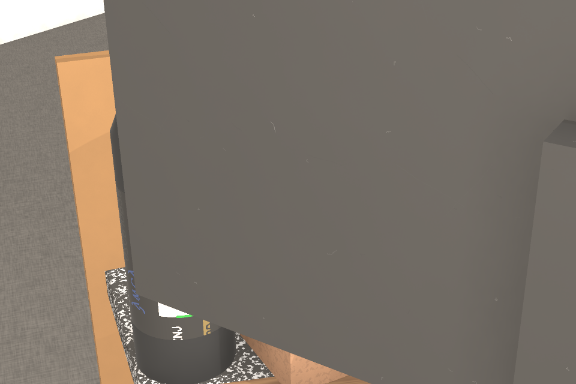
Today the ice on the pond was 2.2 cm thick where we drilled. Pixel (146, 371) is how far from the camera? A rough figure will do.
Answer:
65 cm
